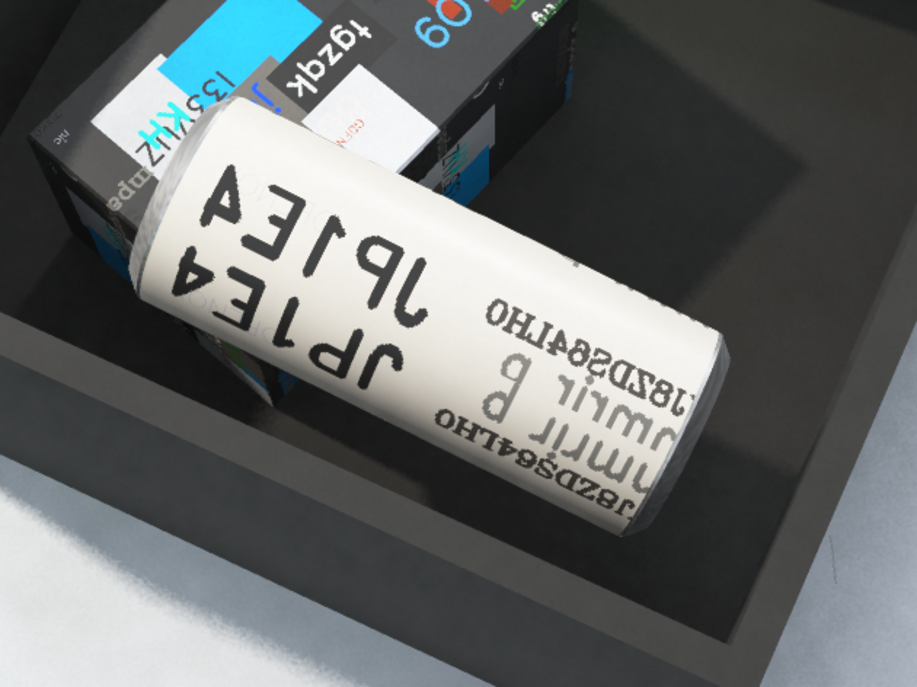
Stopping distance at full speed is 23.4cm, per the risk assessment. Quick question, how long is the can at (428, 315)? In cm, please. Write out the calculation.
Distance from the camera ~ 48.7 cm
Edges: (159, 182), (693, 446)
Apparent span = sqrt((693 - 159)**2 + (446 - 182)**2) = 596 px
Focal length ~ 2180 px
Actual span = distance from the camera * apparent span / focal length = 48.7 * 596 / 2180 = 13.3 cm
